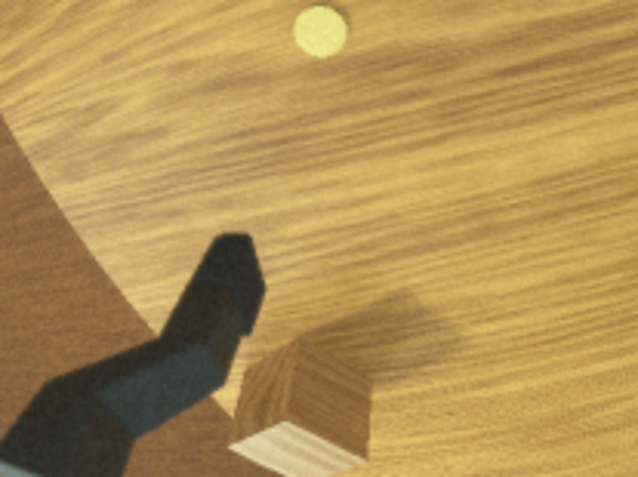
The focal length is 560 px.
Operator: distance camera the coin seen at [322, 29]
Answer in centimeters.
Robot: approximately 18.8 cm
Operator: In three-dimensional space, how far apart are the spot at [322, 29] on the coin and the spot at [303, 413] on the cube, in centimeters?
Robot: approximately 18.3 cm
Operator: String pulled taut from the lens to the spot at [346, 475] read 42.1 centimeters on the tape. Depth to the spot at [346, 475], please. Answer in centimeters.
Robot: 42.1 cm
